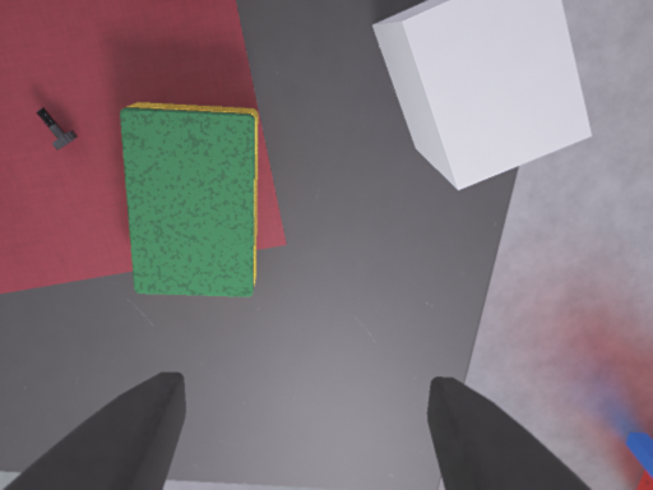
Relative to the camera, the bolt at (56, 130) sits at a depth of 12.2 inches.
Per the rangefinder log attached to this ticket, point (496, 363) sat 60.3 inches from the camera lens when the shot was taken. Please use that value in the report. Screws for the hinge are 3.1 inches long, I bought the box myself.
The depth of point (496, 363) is 60.3 inches.
